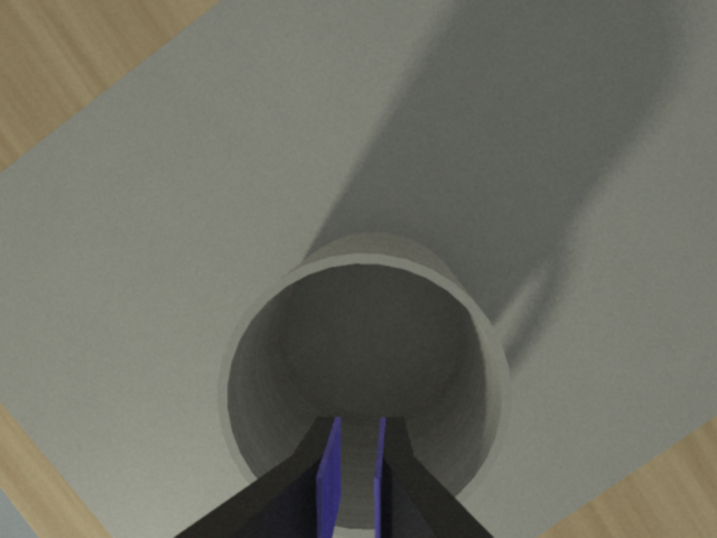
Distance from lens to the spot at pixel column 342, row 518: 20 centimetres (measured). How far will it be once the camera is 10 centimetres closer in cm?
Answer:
10 centimetres.
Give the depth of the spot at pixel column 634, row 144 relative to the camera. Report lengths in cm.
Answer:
About 27.8 centimetres.
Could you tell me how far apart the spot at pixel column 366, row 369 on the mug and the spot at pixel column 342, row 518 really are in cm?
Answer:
About 9.8 centimetres.
